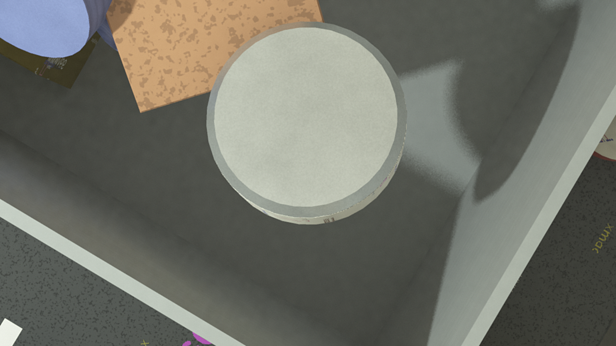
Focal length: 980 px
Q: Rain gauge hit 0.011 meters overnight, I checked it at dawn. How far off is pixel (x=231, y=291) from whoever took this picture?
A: 0.491 meters
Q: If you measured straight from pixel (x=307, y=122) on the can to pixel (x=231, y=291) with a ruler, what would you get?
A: 0.122 meters
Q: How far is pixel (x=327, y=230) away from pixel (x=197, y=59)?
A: 0.18 meters
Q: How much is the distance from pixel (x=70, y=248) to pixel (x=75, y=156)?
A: 0.227 meters
